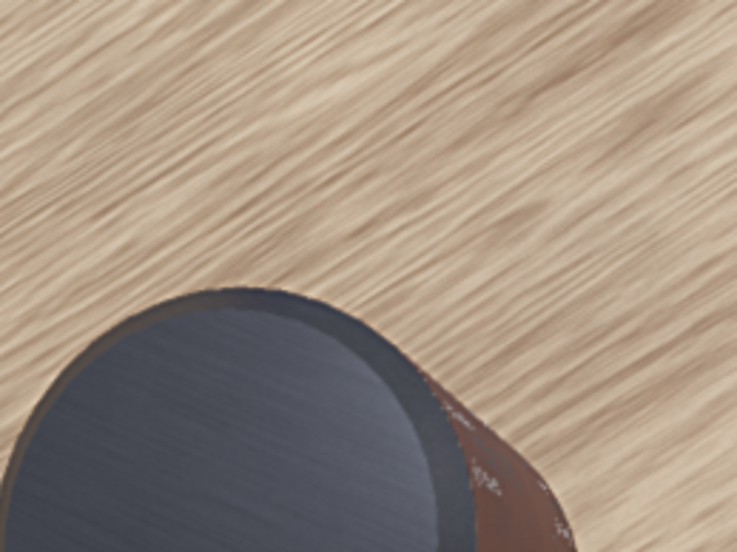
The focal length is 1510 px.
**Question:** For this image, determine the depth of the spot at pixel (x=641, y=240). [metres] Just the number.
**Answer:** 0.312

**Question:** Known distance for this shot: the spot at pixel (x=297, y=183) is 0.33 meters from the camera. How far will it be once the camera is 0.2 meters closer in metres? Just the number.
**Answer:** 0.13

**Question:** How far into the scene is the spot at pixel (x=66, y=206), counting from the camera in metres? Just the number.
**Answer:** 0.343

